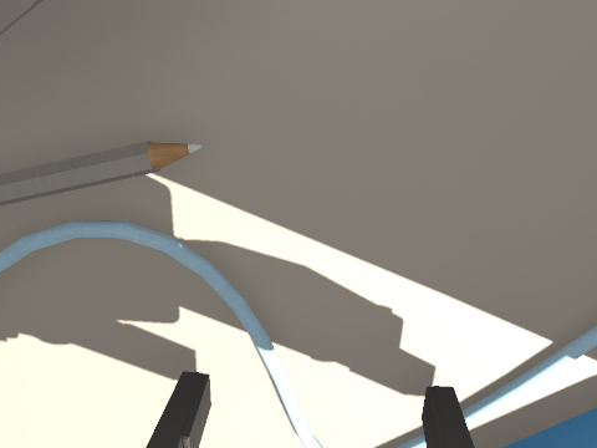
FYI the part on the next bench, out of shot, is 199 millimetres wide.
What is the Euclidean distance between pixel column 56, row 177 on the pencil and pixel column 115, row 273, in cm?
3.2 centimeters.
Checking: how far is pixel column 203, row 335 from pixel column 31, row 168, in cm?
6.2 centimeters.
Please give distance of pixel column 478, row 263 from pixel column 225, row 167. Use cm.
6.9 centimeters.
